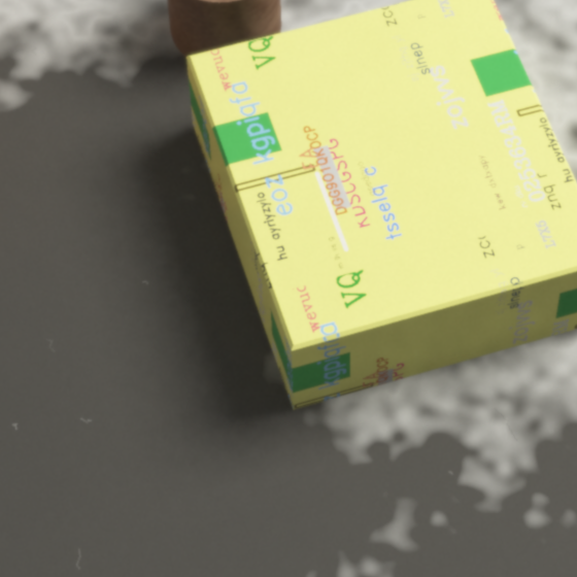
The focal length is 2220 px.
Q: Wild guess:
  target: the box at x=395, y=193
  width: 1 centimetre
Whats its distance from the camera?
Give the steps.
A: Physical size ≈ 7.9 cm
Opposite edges: (232, 235), (557, 142)
Size in the image = sqrt((557 - 232)^2 + (235 - 142)^2) = 338 px
Distance = focal length * physical size / size in the image = 2220 * 7.9 / 338 = 51.9 cm
